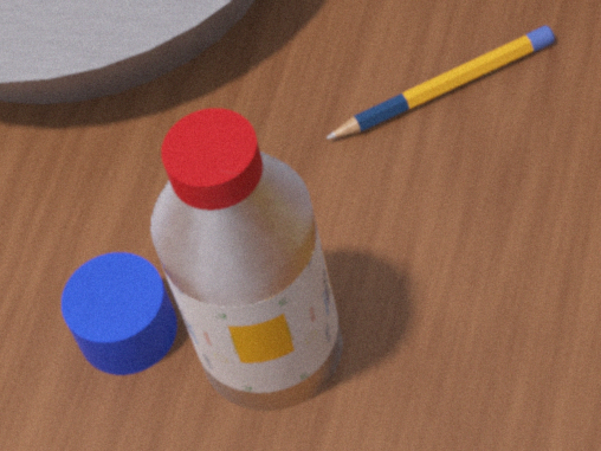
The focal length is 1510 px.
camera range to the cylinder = 56.2 cm
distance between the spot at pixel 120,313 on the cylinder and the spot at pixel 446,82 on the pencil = 16.8 cm
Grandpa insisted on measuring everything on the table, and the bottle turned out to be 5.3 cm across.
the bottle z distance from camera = 49 cm
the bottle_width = 5.3 cm
